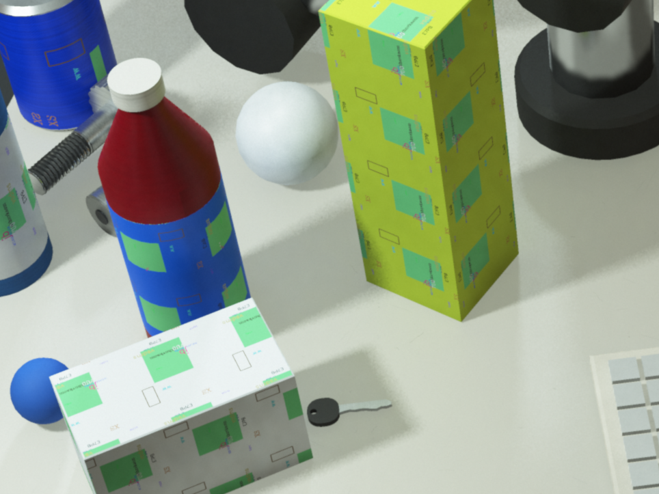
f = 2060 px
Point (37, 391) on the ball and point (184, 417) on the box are 0.123 meters apart.
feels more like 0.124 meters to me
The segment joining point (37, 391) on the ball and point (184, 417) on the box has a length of 0.123 meters.
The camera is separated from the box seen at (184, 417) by 1.125 meters.
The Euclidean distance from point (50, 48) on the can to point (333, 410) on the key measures 0.332 meters.
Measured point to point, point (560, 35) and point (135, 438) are 0.387 meters apart.
